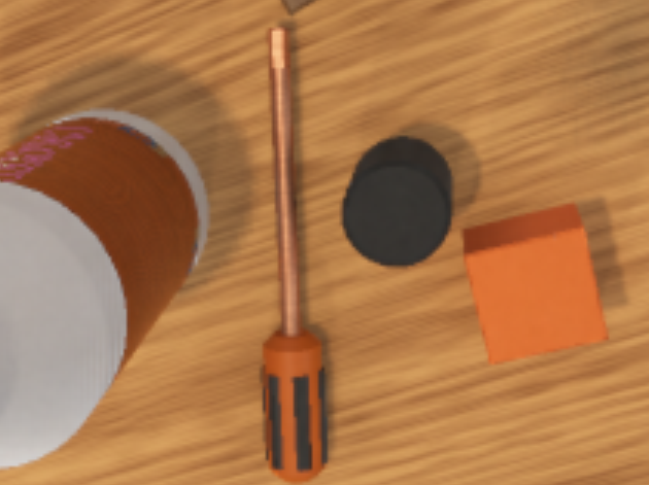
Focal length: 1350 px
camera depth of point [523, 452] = 38.2cm
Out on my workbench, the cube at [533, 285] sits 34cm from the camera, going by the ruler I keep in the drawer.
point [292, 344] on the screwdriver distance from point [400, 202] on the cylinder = 5.7cm
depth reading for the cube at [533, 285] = 34cm
